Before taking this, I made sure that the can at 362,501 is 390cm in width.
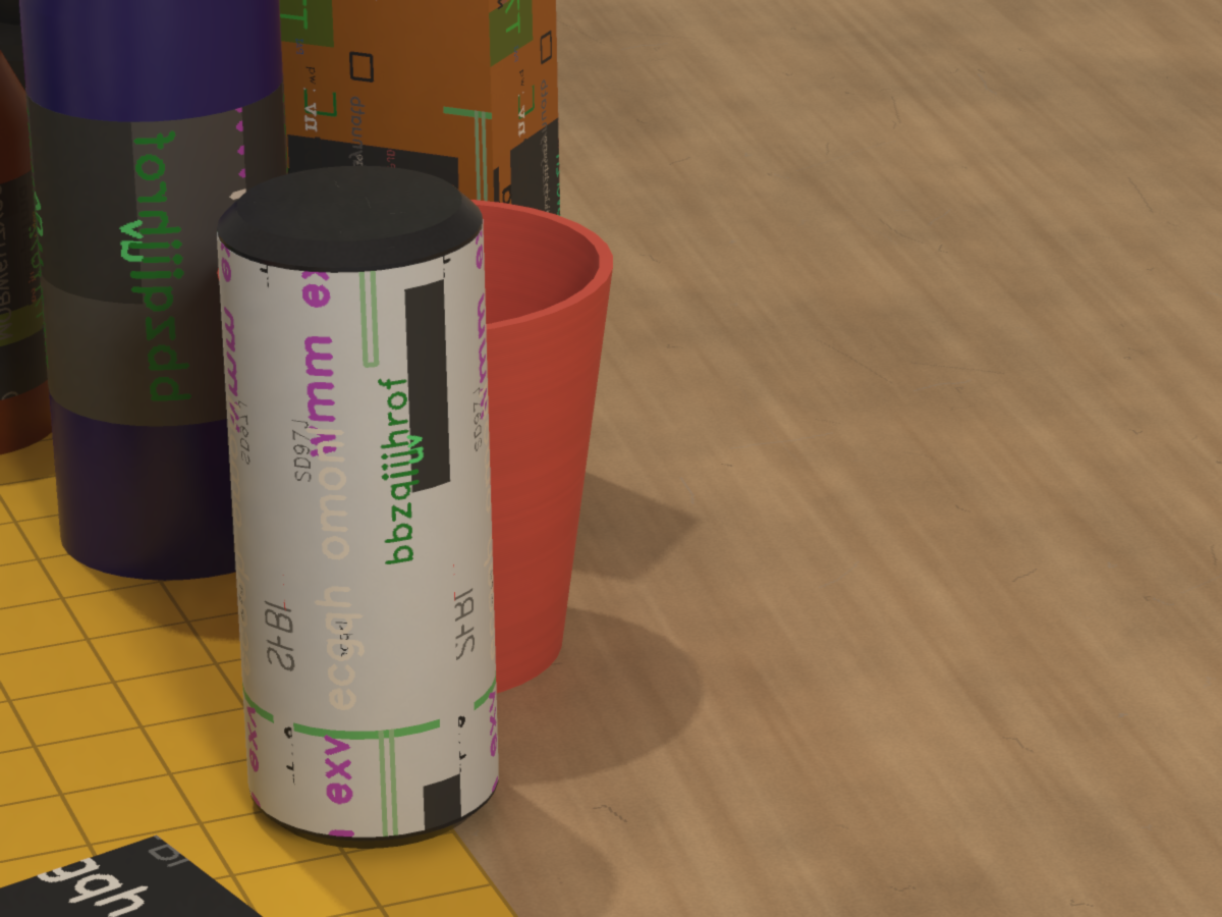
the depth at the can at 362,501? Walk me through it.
390cm can't be right, so I'll go by the picture.
True span ≈ 5.2 cm
Edges: (233, 511), (490, 503)
Span in pixels = √((490 - 233)² + (511 - 503)²) = 257 px
Focal length ≈ 3890 px
Depth = focal length × true span / span in pixels = 3890 × 5.2 / 257 = 78.7 cm
